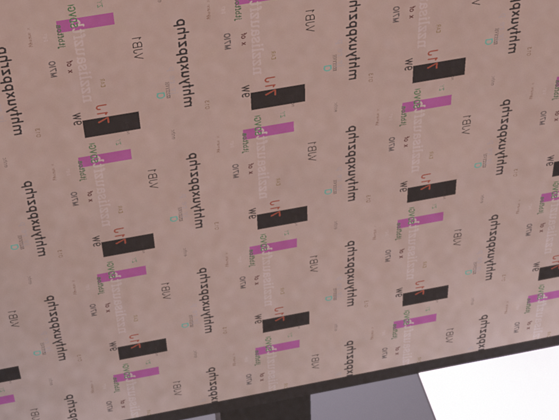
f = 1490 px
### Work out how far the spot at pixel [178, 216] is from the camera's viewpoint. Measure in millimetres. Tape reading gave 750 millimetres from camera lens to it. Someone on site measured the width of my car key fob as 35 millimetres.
No need to estimate: it's 750 millimetres.

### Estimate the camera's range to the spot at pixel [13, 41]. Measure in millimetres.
The depth is 656 millimetres.

